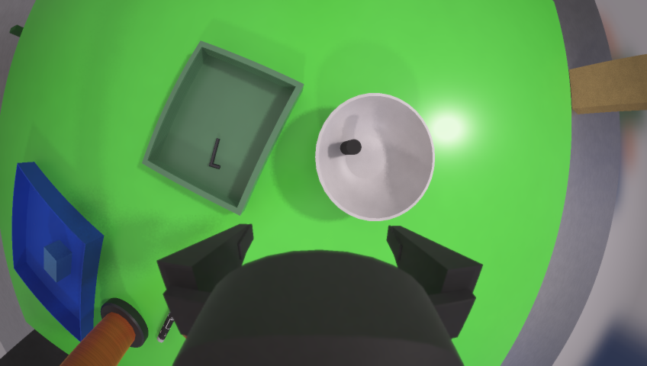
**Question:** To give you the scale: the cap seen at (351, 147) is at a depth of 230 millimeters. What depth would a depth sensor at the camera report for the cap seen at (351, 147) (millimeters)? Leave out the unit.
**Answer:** 230

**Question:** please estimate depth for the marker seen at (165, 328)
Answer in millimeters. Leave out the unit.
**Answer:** 244

